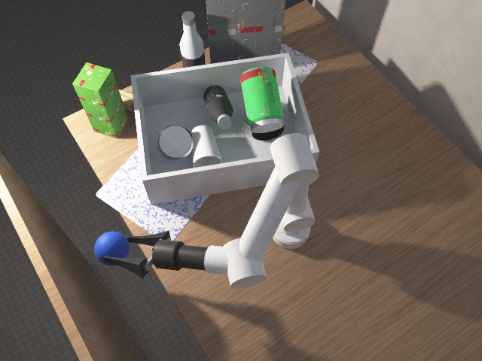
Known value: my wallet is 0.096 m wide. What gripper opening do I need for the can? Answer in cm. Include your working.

Distance from the camera ≈ 119.0 cm
Opposite edges: (157, 143), (193, 143)
Apparent size = 193 - 157 = 36 px
Focal length ≈ 500 px
Real size = distance from the camera · apparent size / focal length = 119.0 · 36 / 500 = 8.6 cm
